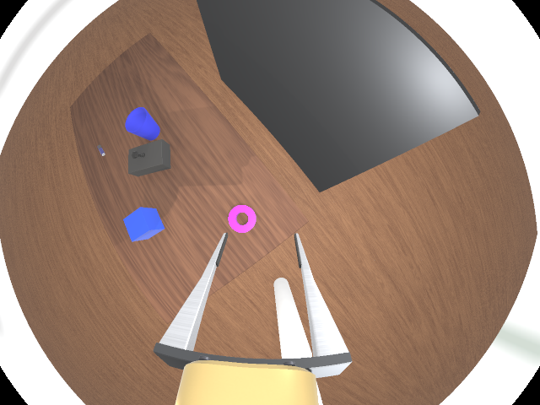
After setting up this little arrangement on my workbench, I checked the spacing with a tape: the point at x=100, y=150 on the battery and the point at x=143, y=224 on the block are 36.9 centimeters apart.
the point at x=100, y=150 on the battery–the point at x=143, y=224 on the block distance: 36.9 centimeters
